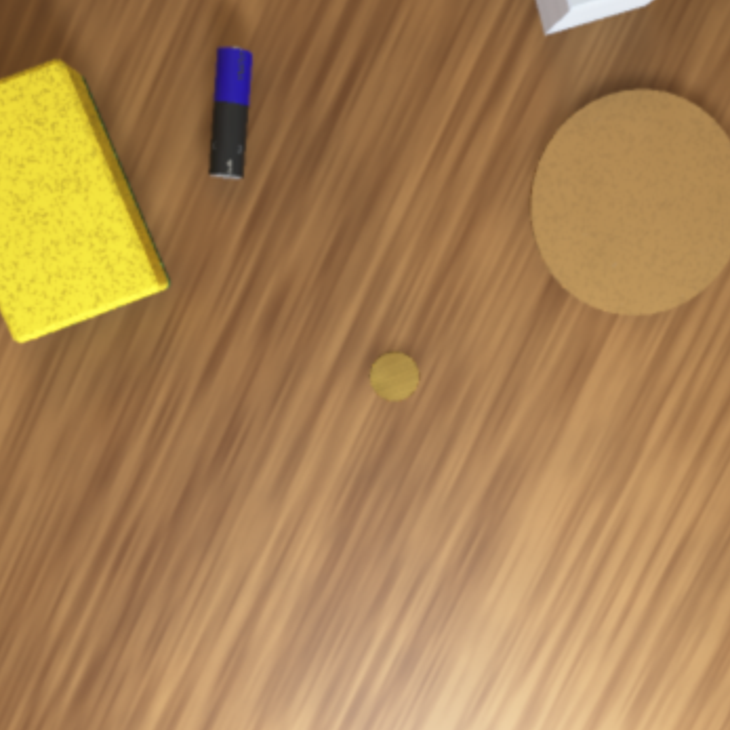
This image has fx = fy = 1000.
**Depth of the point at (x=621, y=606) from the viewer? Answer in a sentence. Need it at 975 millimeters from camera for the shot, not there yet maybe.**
In camera coordinates, the point at (x=621, y=606) has a depth of 459 millimeters.

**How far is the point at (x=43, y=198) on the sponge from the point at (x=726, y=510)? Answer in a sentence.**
The 3D distance between the point at (x=43, y=198) on the sponge and the point at (x=726, y=510) comes to 326 millimeters.

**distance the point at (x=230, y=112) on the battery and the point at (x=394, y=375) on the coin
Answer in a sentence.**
As the crow flies, the point at (x=230, y=112) on the battery to the point at (x=394, y=375) on the coin is 128 millimeters.

